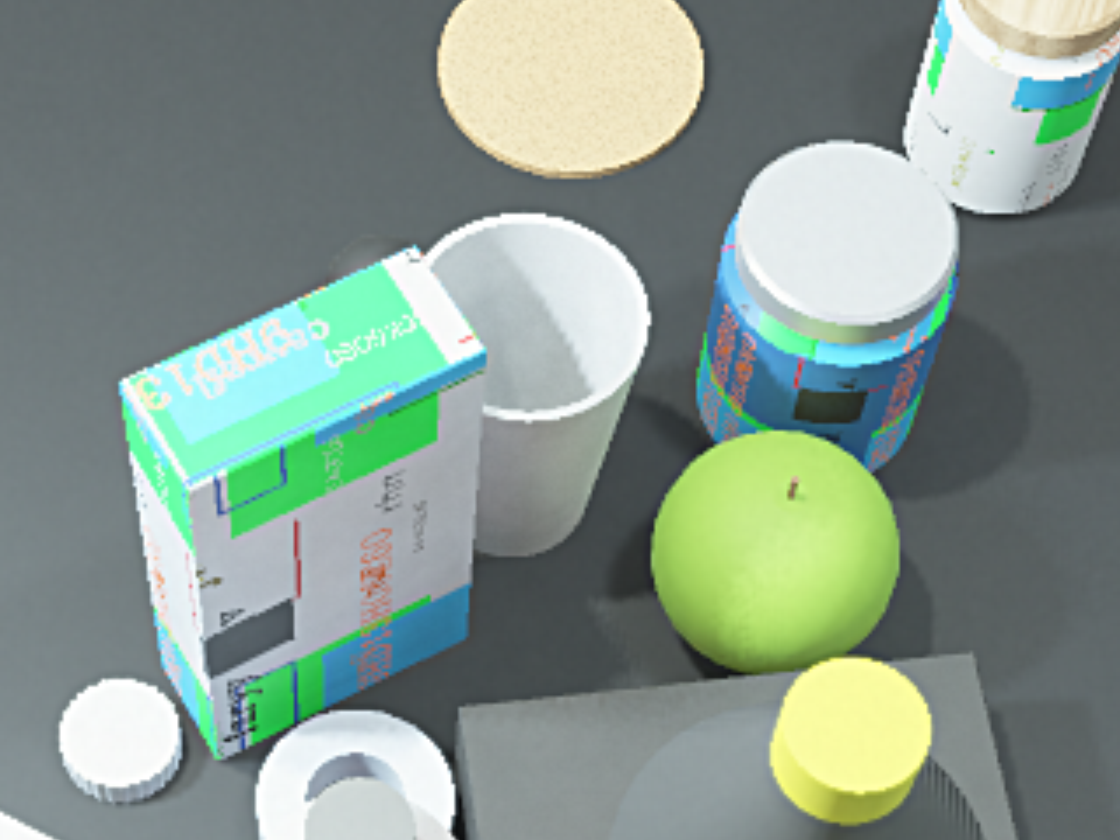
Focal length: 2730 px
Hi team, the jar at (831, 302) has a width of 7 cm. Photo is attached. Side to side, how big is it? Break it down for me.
Actual size ≈ 7.0 cm, as given
No estimate is needed, so the answer is 7.0 cm.
